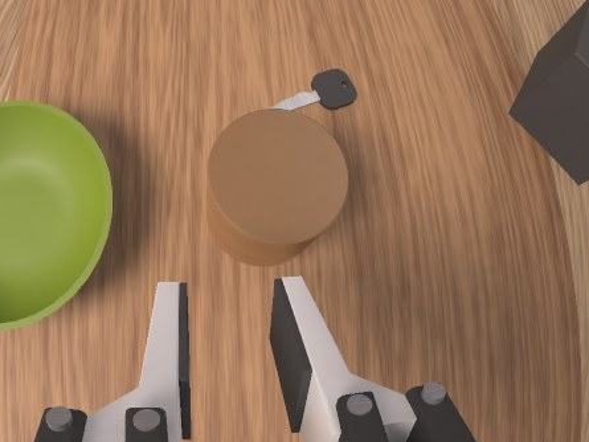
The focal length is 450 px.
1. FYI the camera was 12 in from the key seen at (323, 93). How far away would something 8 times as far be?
It works out to 96 in.
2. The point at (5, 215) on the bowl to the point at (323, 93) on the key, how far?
I get 9 in.
